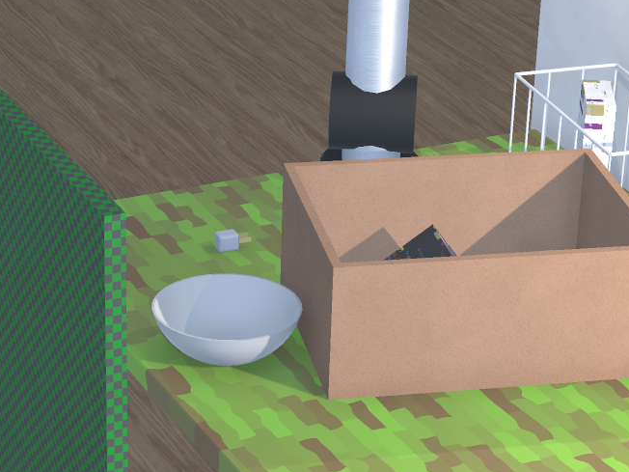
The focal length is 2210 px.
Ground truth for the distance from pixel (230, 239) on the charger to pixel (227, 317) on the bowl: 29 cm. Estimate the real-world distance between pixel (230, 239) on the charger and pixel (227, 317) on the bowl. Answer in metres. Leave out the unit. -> 0.29
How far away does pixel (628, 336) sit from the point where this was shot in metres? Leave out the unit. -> 3.51
